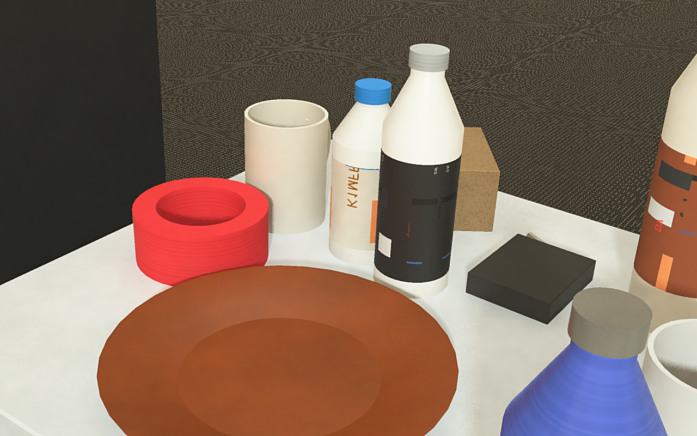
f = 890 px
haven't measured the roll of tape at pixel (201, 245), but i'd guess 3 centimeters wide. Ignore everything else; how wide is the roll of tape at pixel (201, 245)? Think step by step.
Distance from the camera ≈ 74.2 cm
Edges: (134, 235), (268, 225)
Apparent span = √((268 − 134)² + (235 − 225)²) = 134 px
Physical span = distance from the camera × apparent span ÷ focal length = 74.2 × 134 ÷ 890 = 11.2 cm
